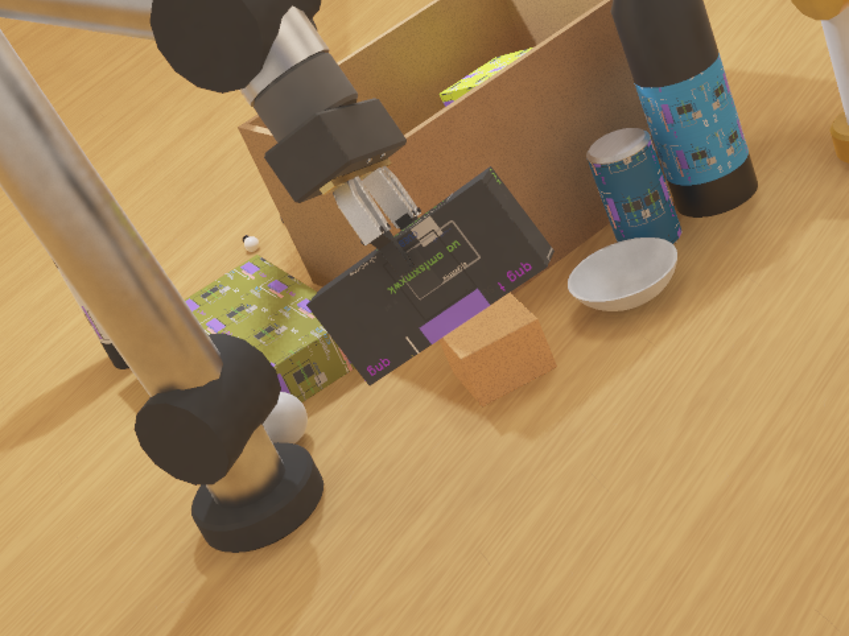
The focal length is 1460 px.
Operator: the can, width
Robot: 6.4 cm.
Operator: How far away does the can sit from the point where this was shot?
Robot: 146.5 cm.
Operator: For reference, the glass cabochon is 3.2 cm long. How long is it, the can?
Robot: 11.1 cm.
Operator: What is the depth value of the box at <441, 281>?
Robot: 111.2 cm.
